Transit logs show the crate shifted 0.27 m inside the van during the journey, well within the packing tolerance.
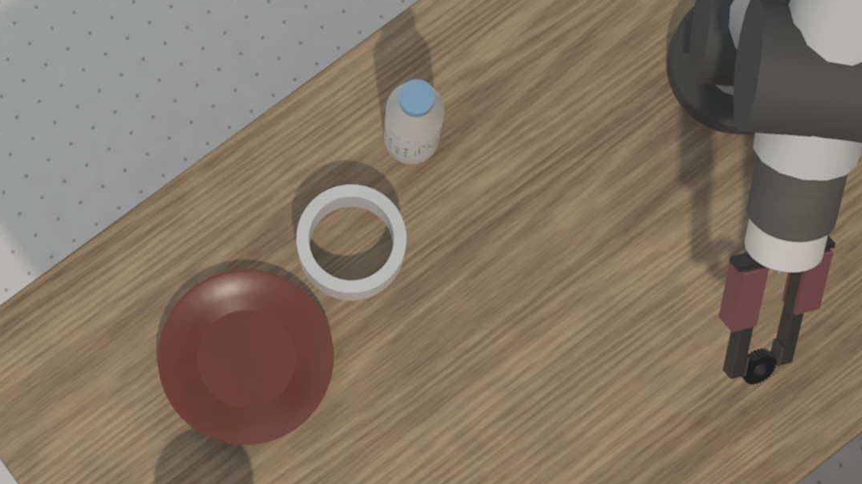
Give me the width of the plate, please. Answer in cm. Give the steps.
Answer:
Depth: about 170.1 cm
Endpoints: (158, 357), (333, 357)
Apparent size = 333 - 158 = 175 px
Focal length: about 1900 px
Physical size = depth * apparent size / focal length = 170.1 * 175 / 1900 = 15.7 cm
